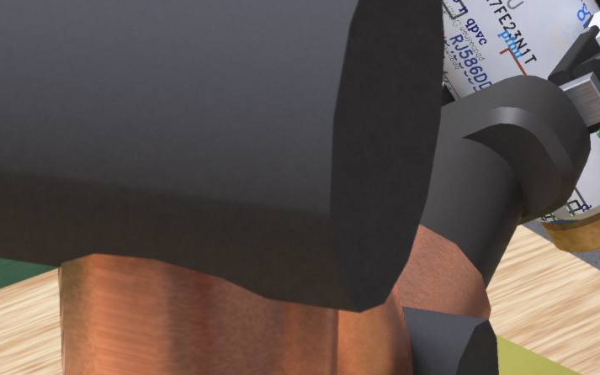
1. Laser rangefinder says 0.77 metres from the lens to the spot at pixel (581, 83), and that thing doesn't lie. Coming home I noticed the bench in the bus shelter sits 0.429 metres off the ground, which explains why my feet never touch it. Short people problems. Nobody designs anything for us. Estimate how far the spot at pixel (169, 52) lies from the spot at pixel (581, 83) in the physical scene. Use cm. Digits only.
41.4
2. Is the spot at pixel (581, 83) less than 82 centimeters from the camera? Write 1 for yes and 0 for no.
1
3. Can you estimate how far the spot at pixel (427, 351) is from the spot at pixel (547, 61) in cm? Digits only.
28.6
